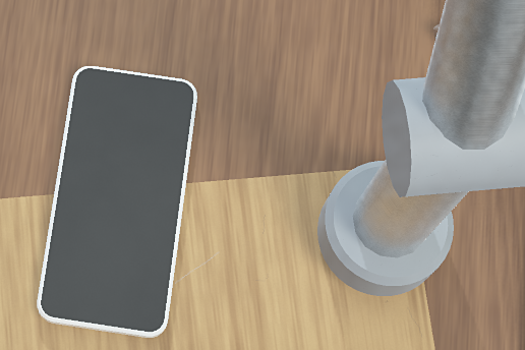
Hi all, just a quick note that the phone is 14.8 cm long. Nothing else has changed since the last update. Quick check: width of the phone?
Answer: 7.1 cm
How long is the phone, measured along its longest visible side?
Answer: 14.8 cm end to end.
